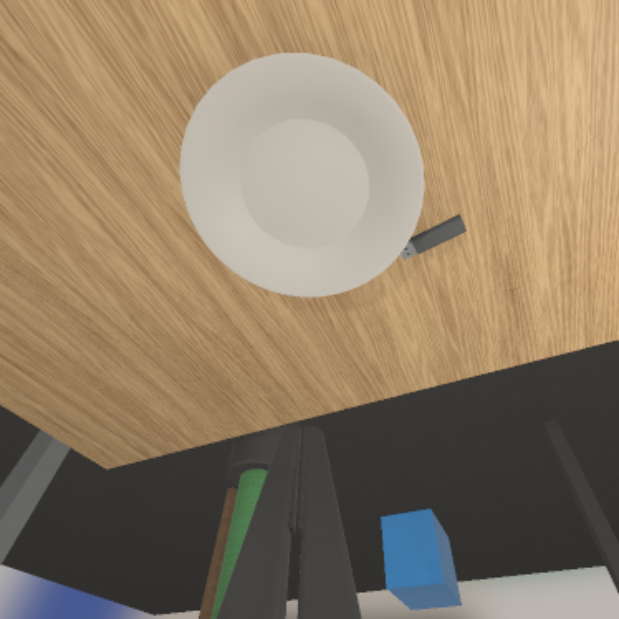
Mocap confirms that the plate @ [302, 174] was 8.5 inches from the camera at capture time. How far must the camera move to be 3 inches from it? 5.5 inches
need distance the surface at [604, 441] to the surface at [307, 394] 73.3 inches
